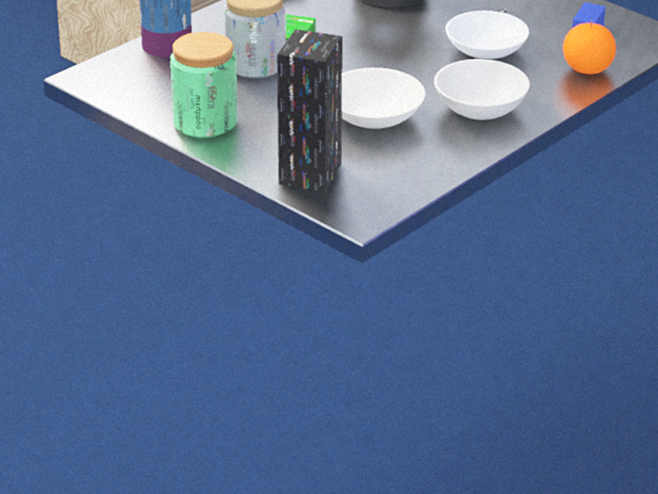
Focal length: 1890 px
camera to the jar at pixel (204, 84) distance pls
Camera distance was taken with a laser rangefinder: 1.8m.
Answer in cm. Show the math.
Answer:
Distance from the camera ≈ 180.0 cm (from the question)
There's nothing to calculate: the depth is 180.0 cm.
